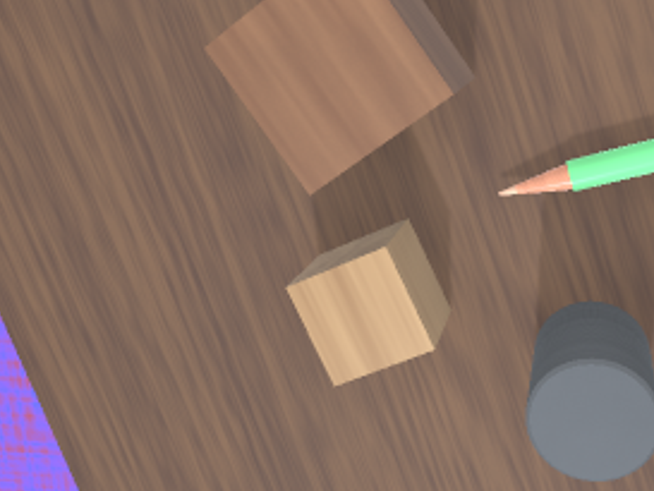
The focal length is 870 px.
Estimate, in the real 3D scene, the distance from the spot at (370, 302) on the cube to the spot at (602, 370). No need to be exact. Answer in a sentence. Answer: The spot at (370, 302) on the cube and the spot at (602, 370) are 8 centimeters apart.
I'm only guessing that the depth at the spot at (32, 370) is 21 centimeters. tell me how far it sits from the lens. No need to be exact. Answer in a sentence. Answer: The distance between the lens and the spot at (32, 370) is 40 centimeters.
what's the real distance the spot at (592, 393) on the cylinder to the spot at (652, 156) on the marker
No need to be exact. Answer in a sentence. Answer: As the crow flies, the spot at (592, 393) on the cylinder to the spot at (652, 156) on the marker is 8 centimeters.
